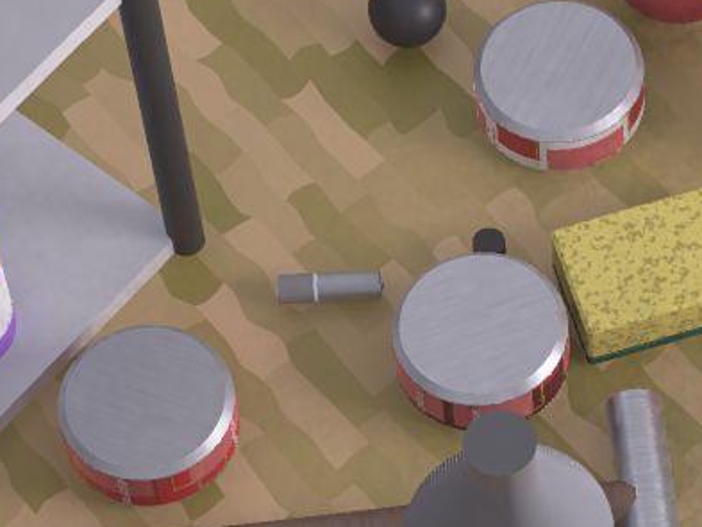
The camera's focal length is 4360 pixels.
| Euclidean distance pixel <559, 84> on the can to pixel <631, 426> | 0.19 metres |
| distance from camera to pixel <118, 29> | 2.23 metres |
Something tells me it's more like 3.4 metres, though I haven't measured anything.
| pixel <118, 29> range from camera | 2.23 metres |
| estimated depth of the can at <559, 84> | 2.16 metres |
